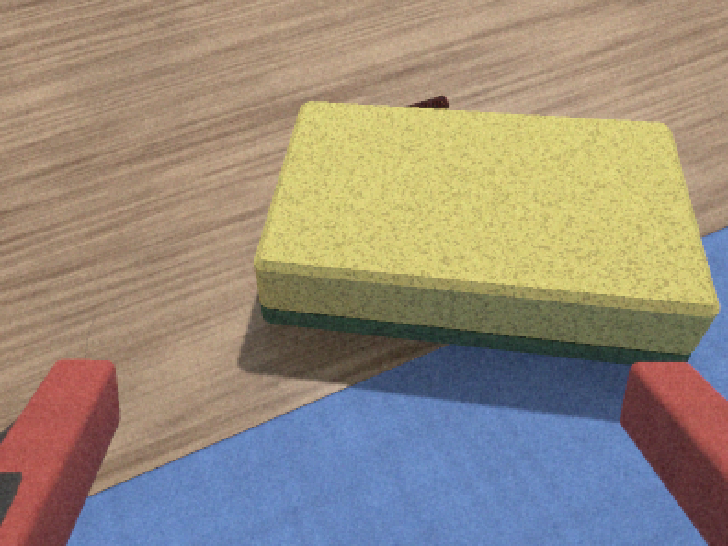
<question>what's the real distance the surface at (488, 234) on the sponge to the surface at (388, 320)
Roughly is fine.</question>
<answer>approx. 0.03 meters</answer>
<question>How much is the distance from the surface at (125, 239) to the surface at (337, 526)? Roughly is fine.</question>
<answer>approx. 0.11 meters</answer>
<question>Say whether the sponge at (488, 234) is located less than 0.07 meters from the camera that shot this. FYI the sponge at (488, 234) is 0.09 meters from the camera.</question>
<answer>no</answer>
